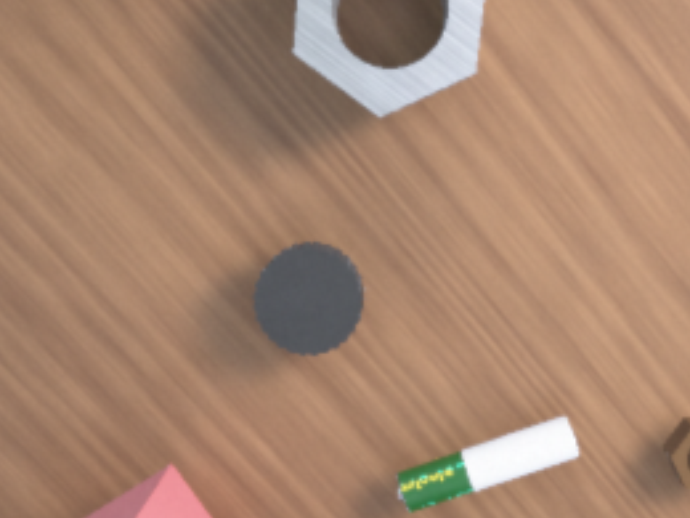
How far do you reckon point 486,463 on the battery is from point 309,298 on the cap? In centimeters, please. 5.9cm
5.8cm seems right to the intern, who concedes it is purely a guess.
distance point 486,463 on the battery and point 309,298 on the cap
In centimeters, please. 5.9cm
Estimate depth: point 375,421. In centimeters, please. 23.9cm
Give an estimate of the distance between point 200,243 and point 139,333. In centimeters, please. 2.7cm
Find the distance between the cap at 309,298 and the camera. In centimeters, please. 22.3cm
